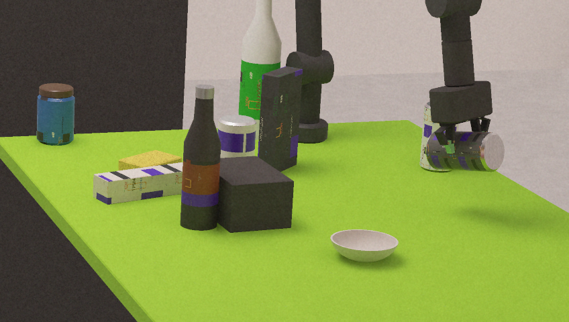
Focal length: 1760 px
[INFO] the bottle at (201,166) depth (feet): 9.2
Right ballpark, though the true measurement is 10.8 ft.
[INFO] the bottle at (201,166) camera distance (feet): 10.8
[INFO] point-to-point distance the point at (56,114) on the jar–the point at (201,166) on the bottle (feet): 2.1
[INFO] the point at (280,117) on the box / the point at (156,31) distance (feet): 4.9
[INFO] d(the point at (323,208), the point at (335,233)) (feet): 0.9
